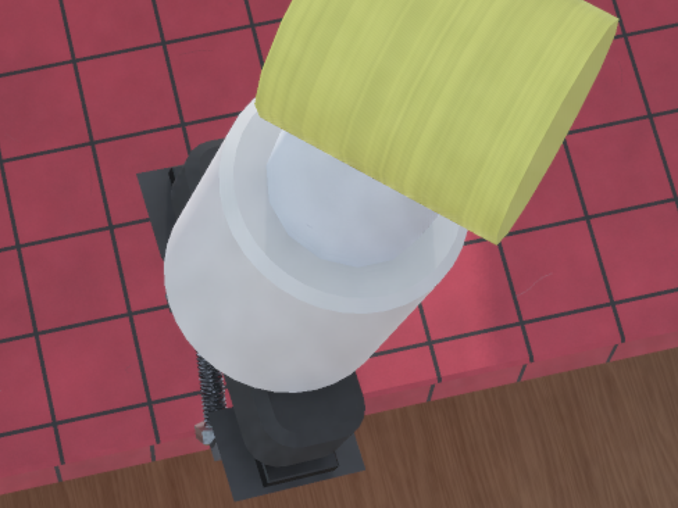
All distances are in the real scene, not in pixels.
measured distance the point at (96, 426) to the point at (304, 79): 49 centimetres
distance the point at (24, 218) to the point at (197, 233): 42 centimetres
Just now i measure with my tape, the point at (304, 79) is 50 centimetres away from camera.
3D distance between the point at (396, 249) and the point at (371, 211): 3 centimetres
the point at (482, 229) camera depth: 51 centimetres
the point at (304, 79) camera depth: 50 centimetres
